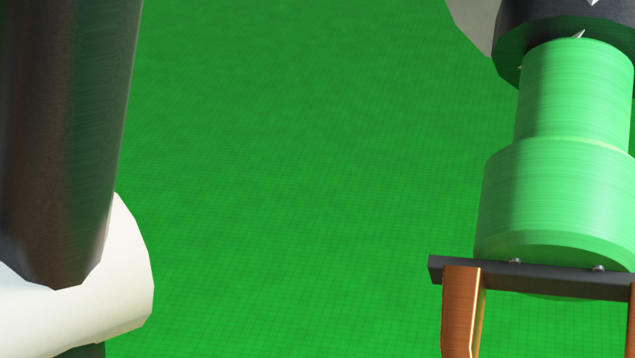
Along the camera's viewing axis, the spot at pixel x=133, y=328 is 81.1 centimeters out.
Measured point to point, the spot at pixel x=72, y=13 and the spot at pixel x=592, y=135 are 26.5 centimeters apart.
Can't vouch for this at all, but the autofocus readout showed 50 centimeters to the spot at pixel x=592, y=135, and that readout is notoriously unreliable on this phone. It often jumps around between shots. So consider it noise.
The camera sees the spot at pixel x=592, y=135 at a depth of 51.5 centimeters.
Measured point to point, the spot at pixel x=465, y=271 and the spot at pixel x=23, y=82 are 26.9 centimeters apart.
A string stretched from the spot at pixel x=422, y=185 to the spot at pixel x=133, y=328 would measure 196.8 centimeters.
